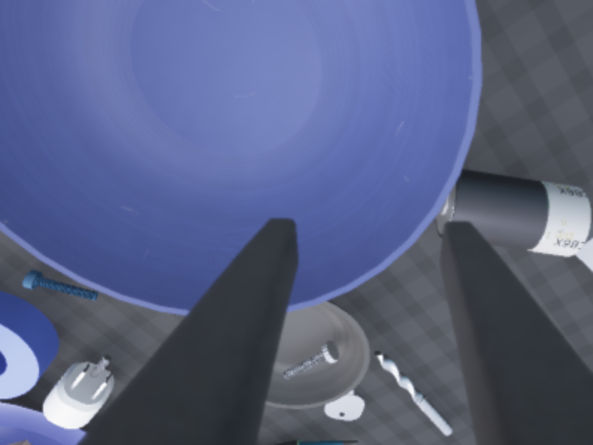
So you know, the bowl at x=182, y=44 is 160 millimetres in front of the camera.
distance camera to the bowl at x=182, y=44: 160 millimetres.
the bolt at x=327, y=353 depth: 215 millimetres.
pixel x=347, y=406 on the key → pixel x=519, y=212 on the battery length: 147 millimetres.
